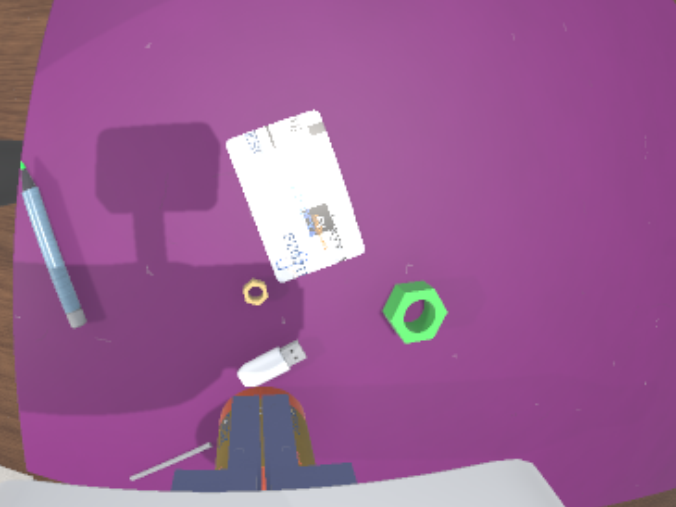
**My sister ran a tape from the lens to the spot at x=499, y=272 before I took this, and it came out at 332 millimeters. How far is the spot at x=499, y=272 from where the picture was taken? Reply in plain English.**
That's 332 millimeters.

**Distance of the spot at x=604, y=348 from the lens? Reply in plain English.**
The camera is 389 millimeters from the spot at x=604, y=348.

